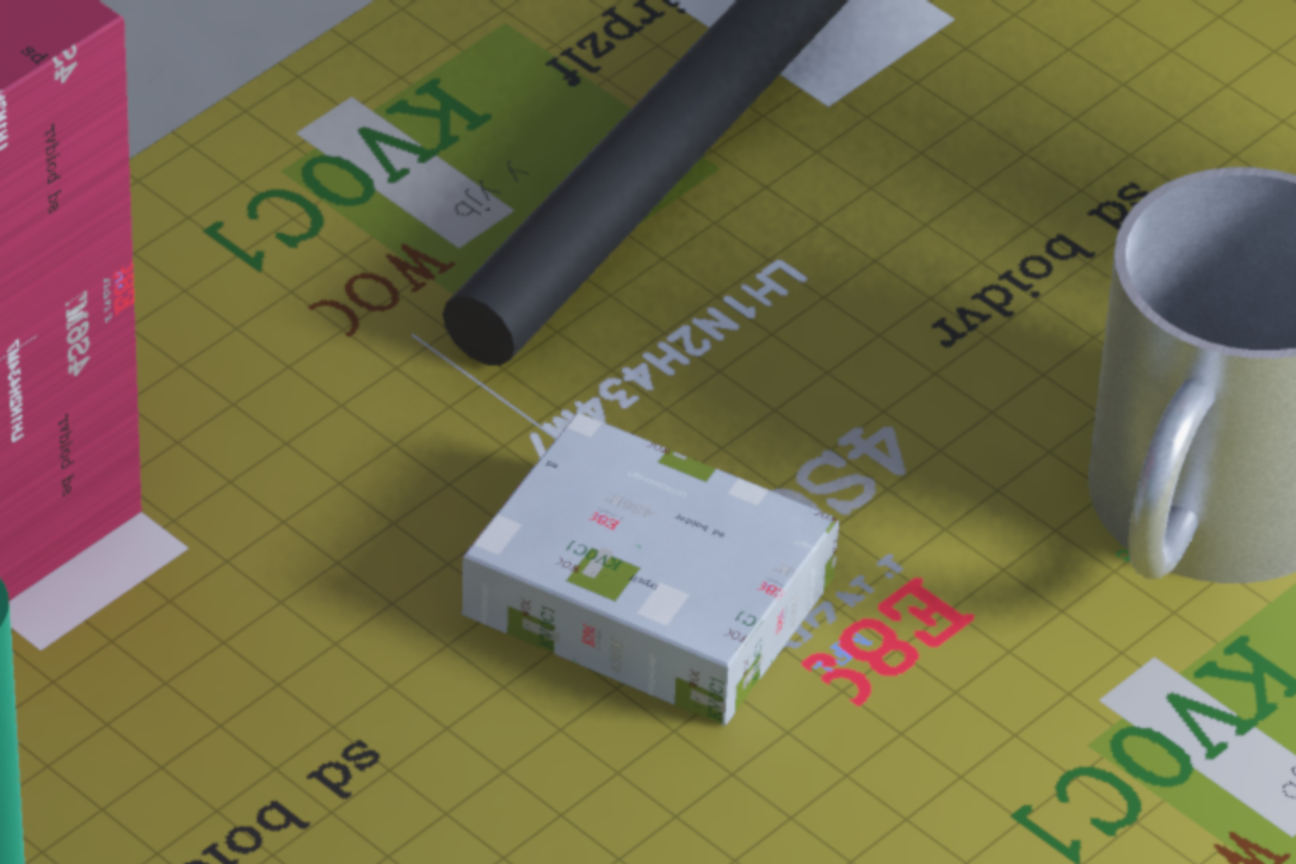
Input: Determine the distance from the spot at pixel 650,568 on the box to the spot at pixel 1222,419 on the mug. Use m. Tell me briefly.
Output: Looks like 0.16 m.
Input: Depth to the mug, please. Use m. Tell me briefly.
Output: 1.77 m, roughly.
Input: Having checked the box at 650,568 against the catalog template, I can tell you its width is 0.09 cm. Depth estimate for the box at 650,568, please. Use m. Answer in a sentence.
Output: It's about 1.79 m away.
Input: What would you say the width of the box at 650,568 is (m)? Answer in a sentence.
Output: About 0.09 m, going by the photo. Is 0.09 cm a typo?
